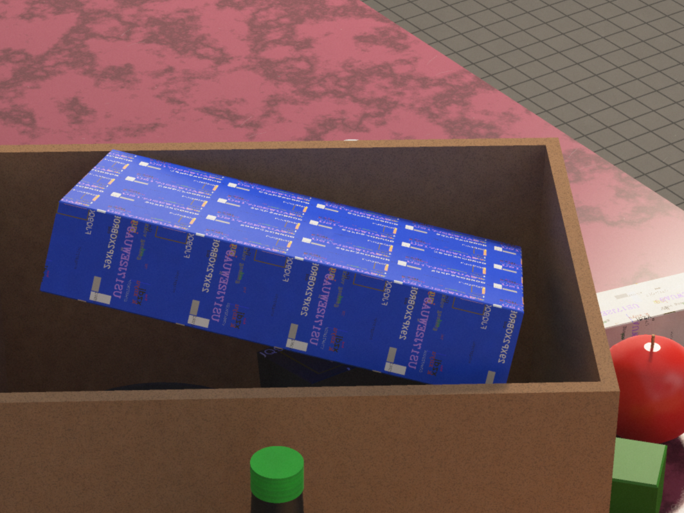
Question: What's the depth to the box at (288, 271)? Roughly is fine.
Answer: 5 feet

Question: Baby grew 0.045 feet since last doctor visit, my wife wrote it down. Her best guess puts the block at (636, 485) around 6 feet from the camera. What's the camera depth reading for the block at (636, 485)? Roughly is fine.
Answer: 5 feet

